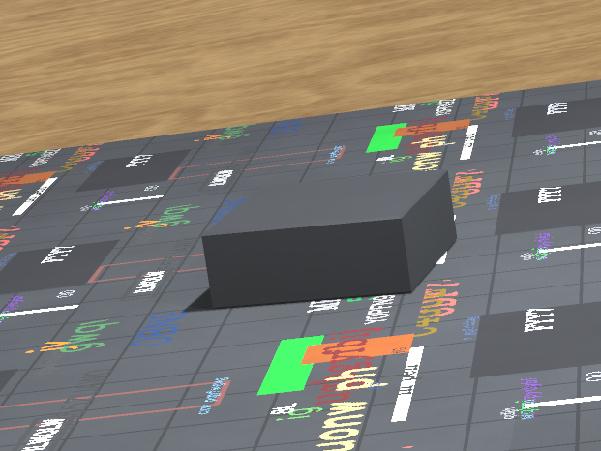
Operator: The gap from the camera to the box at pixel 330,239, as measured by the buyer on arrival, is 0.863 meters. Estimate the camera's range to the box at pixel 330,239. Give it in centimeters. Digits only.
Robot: 86.3
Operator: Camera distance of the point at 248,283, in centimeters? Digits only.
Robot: 87.4
